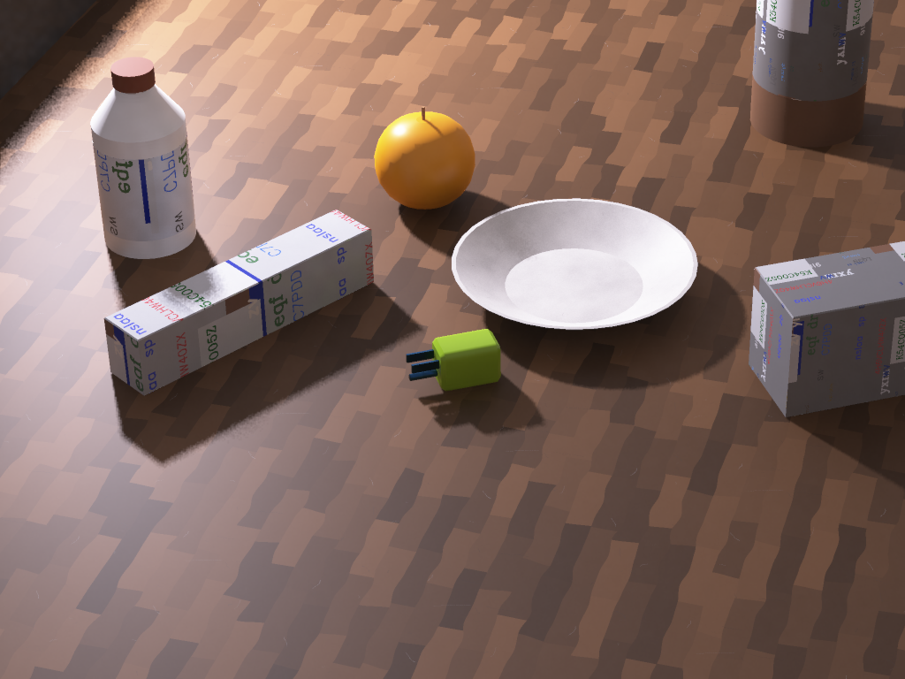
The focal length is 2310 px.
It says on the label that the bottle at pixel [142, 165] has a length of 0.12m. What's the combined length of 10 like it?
That comes to 1.2m.
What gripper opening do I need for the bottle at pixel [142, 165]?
0.05m
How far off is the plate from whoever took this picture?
Depth: 1.35m.
